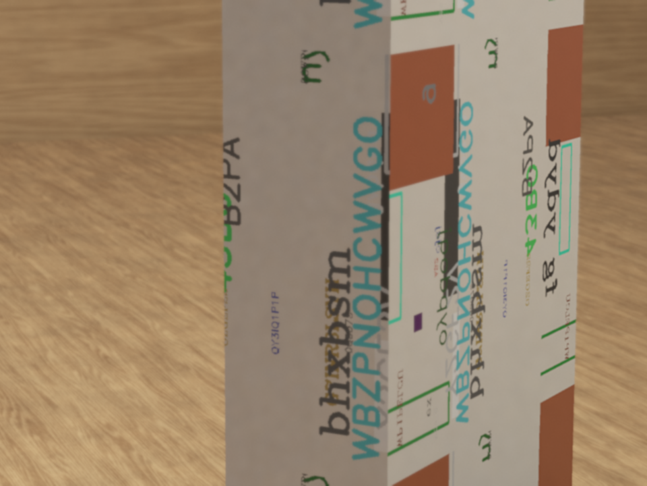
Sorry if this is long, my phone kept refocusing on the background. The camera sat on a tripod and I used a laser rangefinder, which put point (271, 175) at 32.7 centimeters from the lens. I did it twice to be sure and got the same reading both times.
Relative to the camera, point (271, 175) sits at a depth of 32.7 centimeters.
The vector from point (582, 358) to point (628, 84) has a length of 176.5 centimeters.
